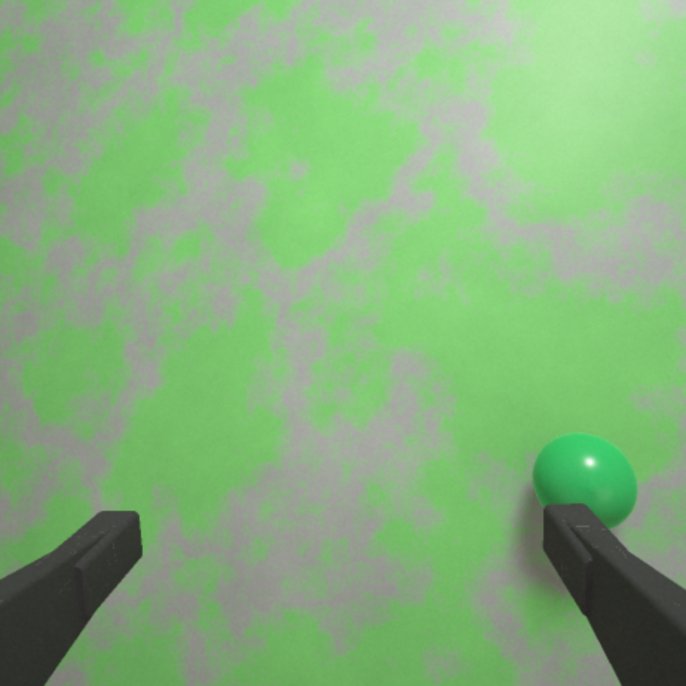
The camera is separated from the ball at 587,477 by 18.4 cm.
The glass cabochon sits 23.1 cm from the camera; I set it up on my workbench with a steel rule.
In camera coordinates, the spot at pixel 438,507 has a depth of 24.1 cm.
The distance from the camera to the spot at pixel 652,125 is 23.4 cm.
